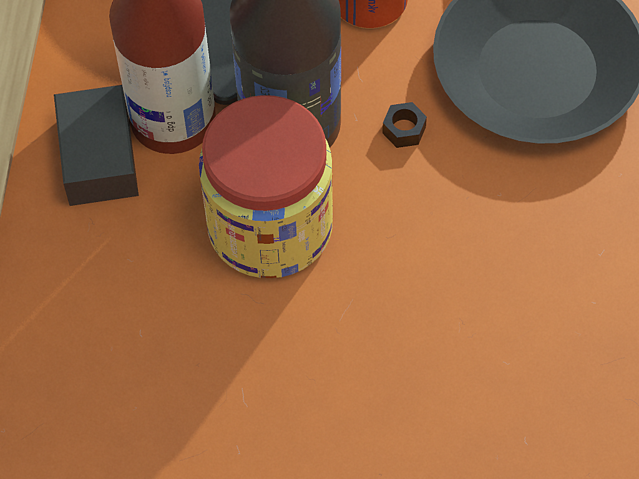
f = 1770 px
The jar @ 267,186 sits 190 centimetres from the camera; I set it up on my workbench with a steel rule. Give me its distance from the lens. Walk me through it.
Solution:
Distance from the camera ≈ 190.0 cm (given)
No estimate is needed, so the answer is 190.0 cm.
